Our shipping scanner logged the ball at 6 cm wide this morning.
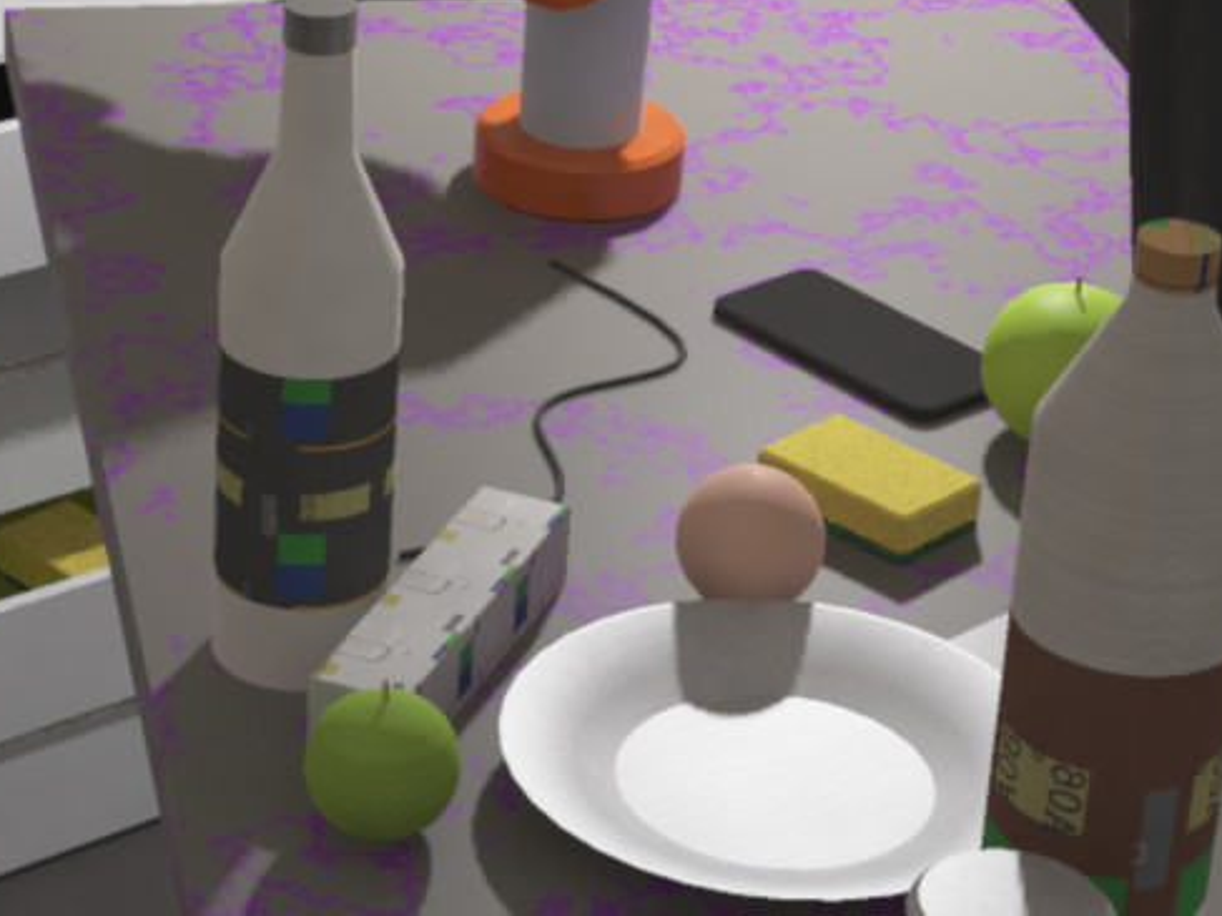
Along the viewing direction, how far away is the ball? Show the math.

Physical span = 6.0 cm, as given
Endpoints: (678, 532), (824, 532)
Span in the image = 824 - 678 = 146 px
Focal length ≈ 4030 px
Distance from the camera = focal length × physical span / span in the image = 4030 × 6.0 / 146 = 165.6 cm
